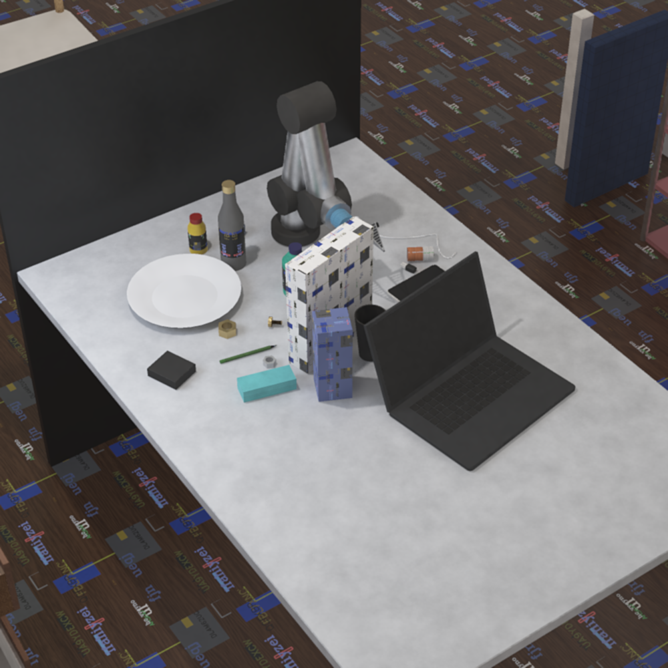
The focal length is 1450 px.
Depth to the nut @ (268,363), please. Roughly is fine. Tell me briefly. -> Roughly 3.1 m from the viewpoint.
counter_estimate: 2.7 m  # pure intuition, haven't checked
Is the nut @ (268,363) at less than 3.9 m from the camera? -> Yes
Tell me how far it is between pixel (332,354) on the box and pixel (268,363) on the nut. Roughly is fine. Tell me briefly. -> About 0.2 m apart.
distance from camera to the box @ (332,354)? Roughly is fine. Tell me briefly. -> The depth is 3 m.
